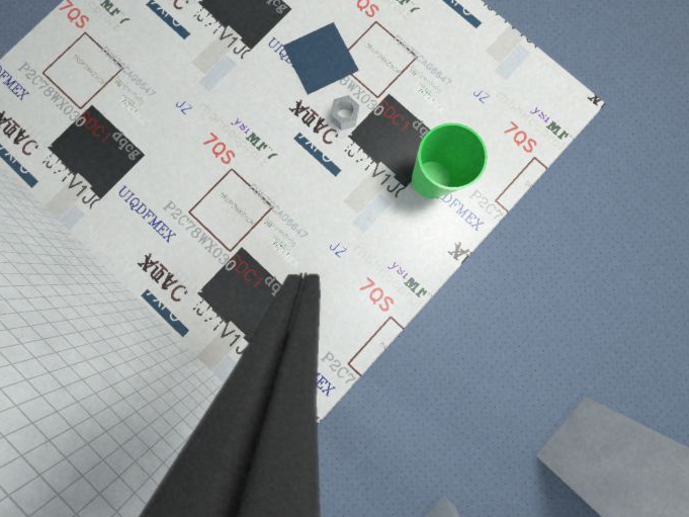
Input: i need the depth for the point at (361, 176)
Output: 42.6 centimeters.
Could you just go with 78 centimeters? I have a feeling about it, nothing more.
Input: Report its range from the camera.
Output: 42.6 centimeters.
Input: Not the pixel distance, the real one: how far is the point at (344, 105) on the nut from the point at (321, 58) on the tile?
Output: 8.8 centimeters.
